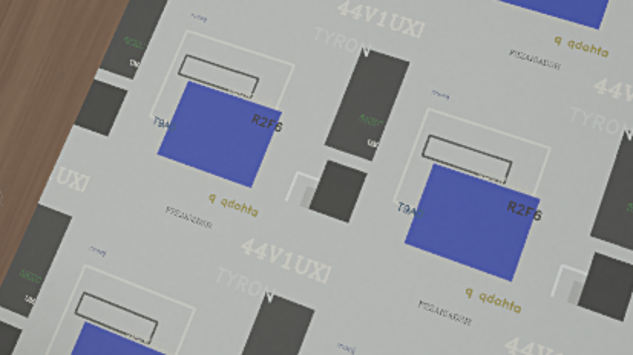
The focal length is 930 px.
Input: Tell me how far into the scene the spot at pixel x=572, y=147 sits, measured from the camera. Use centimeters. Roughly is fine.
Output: approximately 31 cm
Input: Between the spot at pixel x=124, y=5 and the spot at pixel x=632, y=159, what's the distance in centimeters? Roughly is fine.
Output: approximately 19 cm
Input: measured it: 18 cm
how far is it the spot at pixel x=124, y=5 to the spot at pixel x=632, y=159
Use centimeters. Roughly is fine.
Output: 18 cm
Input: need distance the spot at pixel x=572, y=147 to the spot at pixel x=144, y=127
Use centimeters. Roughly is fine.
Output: approximately 14 cm
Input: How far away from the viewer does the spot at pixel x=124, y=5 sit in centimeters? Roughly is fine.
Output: approximately 33 cm
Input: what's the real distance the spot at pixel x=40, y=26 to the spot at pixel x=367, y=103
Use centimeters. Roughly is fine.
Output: approximately 12 cm
